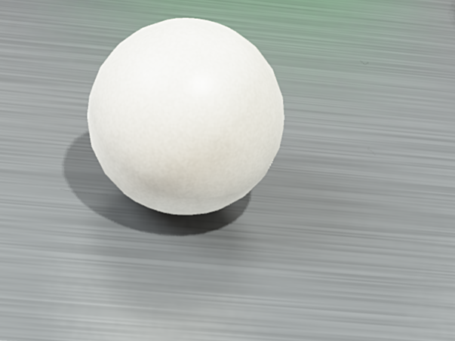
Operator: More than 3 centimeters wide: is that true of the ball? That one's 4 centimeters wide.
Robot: yes
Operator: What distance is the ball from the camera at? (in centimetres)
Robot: 26 centimeters
